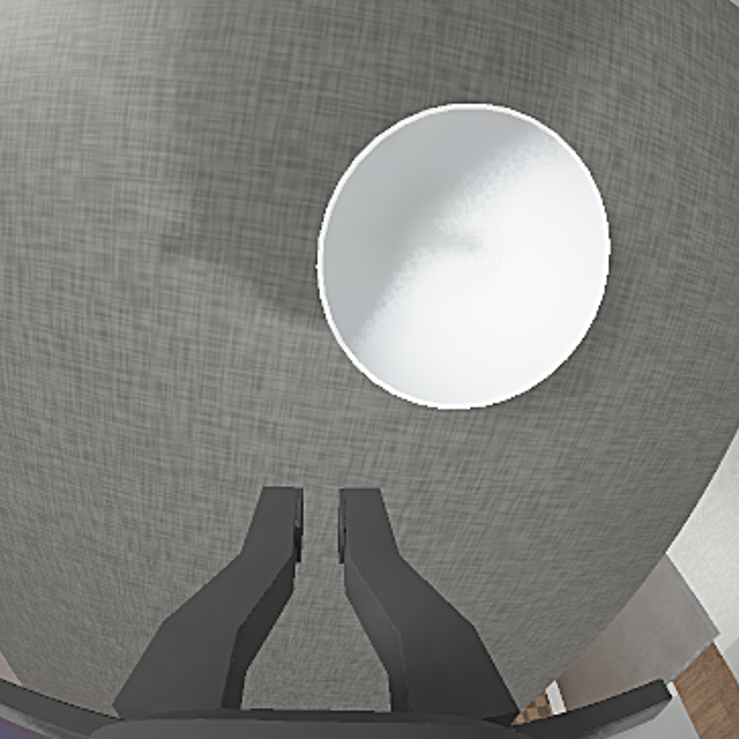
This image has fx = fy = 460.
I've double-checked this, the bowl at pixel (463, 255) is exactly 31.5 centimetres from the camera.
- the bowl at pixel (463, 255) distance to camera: 31.5 centimetres
